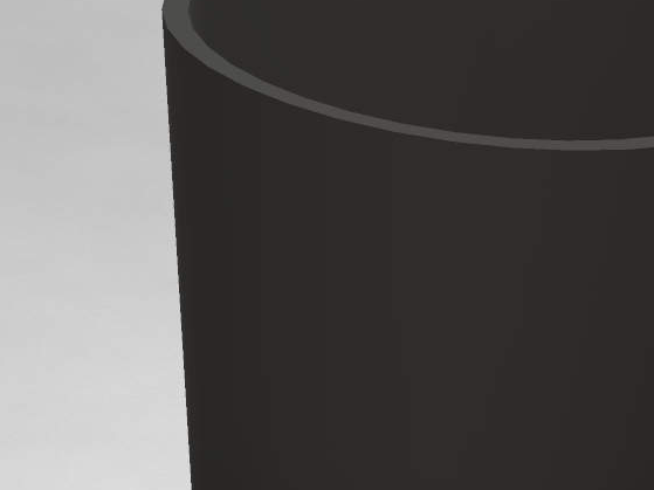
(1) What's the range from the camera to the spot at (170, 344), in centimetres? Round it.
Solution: 62 cm
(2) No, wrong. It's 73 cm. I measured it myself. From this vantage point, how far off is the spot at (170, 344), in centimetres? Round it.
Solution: 73 cm
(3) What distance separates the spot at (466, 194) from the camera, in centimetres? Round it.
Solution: 56 cm
